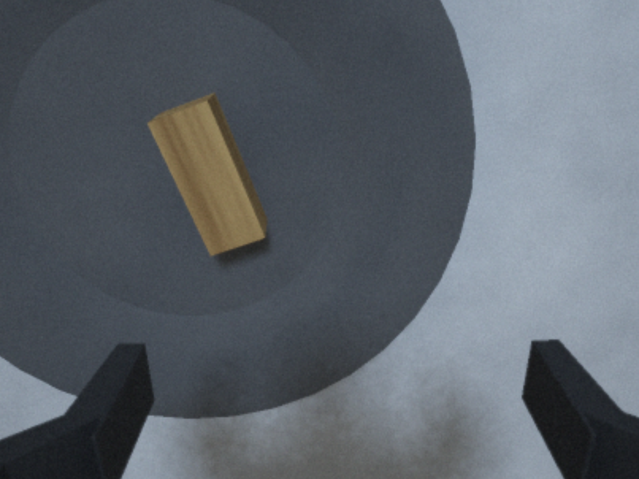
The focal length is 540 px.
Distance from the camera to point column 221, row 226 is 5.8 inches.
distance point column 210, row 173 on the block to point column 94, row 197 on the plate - 1.6 inches.
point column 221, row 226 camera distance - 5.8 inches.
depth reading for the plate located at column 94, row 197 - 6.2 inches.
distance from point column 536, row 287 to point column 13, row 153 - 6.5 inches.
